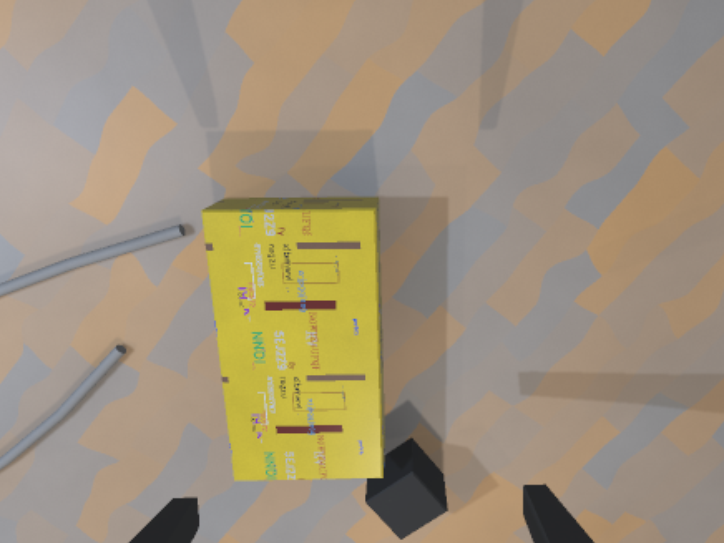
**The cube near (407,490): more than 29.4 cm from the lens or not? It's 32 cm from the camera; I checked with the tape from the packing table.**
yep

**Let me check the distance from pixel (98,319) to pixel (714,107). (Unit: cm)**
37.4 cm

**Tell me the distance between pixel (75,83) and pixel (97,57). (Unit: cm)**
1.9 cm

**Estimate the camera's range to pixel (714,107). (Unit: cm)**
27.8 cm

